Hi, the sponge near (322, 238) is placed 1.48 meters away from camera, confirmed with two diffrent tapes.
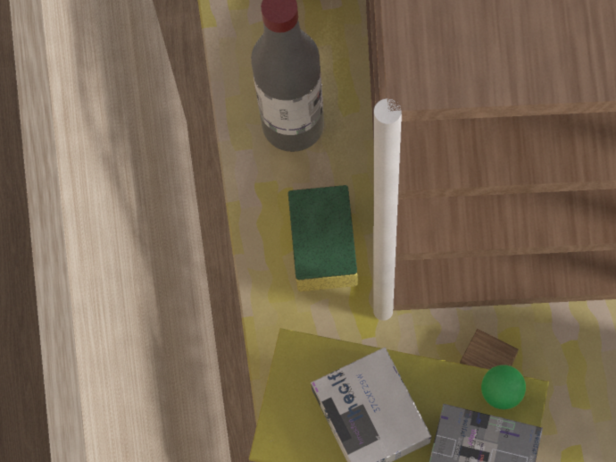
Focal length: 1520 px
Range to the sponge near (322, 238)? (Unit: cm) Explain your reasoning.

Depth = 148.0 cm (your figure)
No estimate is needed, so the answer is 148.0 cm.
